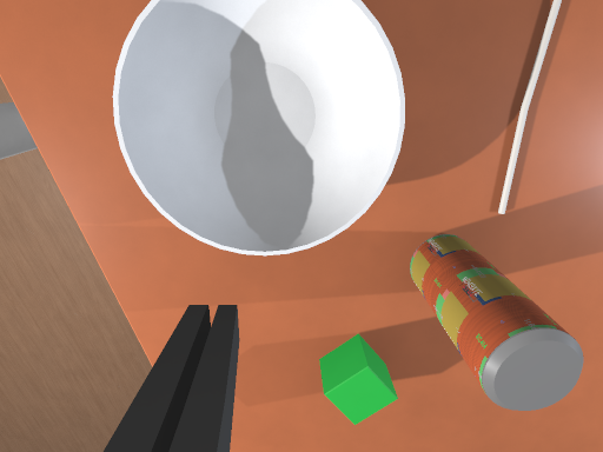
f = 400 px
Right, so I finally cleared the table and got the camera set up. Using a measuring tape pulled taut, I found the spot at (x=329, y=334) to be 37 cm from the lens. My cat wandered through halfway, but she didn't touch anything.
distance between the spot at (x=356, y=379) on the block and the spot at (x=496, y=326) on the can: 15 cm
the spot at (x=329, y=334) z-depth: 37 cm
